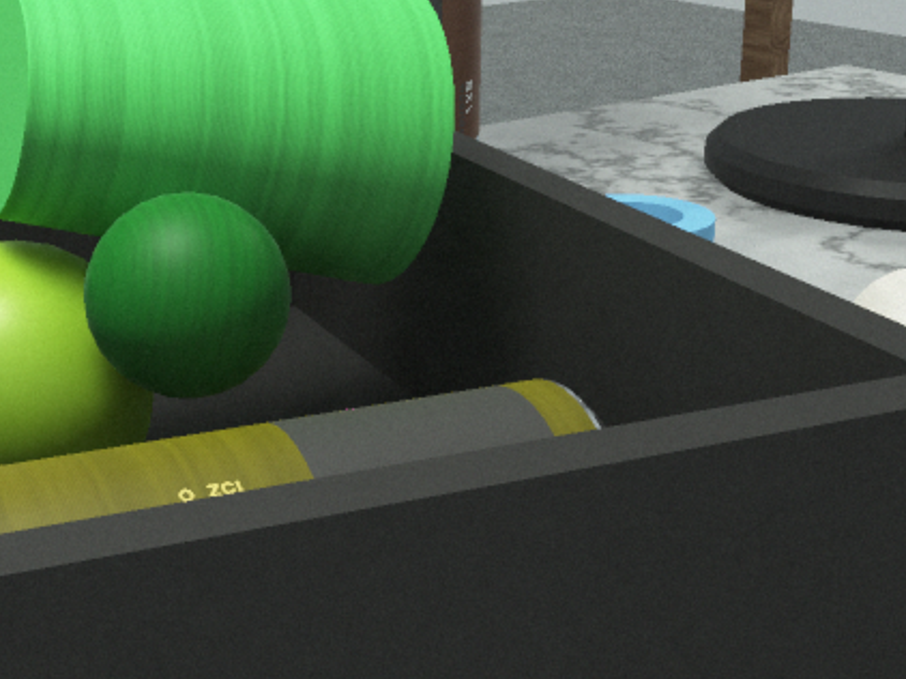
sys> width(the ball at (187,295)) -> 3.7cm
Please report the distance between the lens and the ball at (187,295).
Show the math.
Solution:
Physical size: about 3.7 cm, as given
Edges: (84, 296), (288, 296)
Size in pixels = 288 - 84 = 204 px
Focal length: about 1760 px
Distance = focal length * physical size / size in pixels = 1760 * 3.7 / 204 = 31.9 cm
